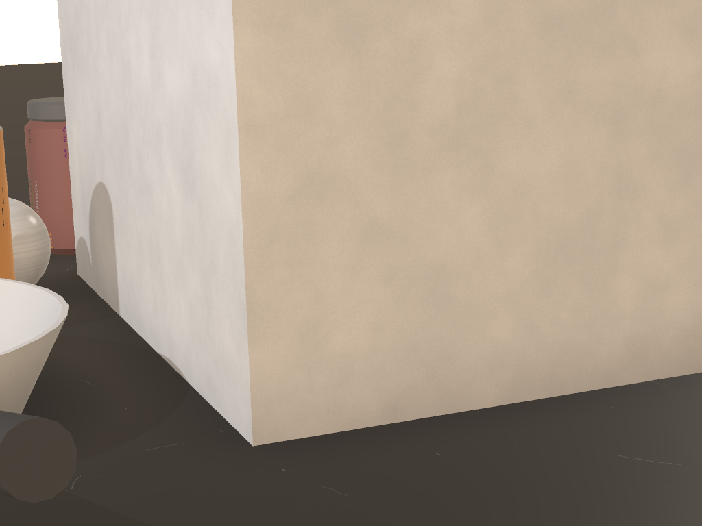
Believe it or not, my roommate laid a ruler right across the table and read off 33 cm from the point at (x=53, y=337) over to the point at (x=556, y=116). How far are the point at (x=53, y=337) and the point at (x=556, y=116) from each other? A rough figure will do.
Measured in 3D, the distance from the point at (x=53, y=337) to the point at (x=556, y=116) is 33 cm.

